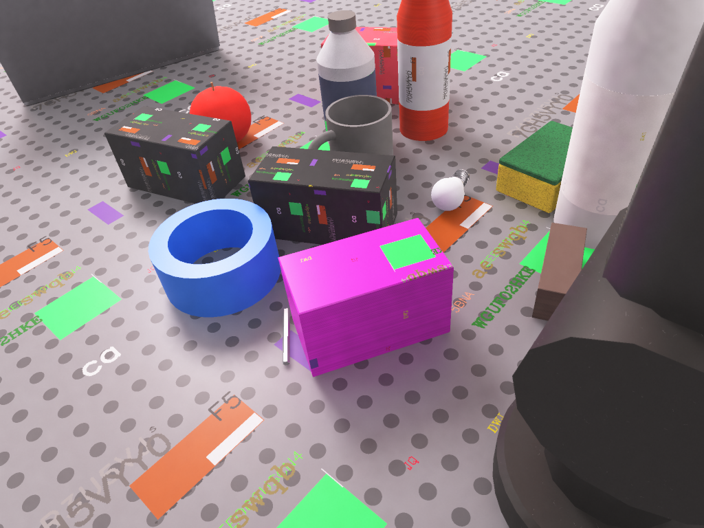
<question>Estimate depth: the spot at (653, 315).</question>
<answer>The depth of the spot at (653, 315) is 7.7 inches.</answer>
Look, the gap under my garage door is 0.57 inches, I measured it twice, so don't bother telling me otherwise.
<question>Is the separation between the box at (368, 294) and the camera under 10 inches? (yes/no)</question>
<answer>No</answer>
